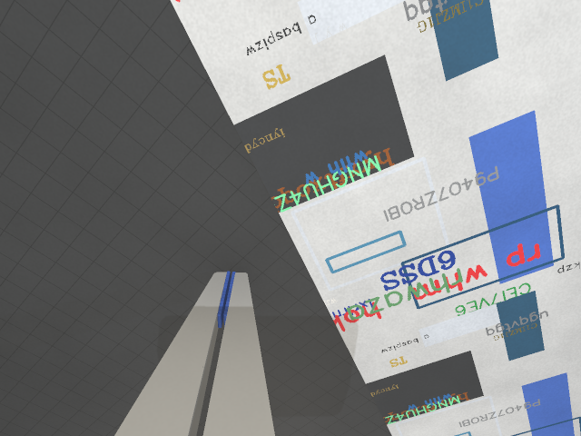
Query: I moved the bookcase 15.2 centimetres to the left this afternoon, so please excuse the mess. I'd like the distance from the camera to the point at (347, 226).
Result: 11 centimetres
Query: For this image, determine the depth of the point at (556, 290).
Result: 12.4 centimetres
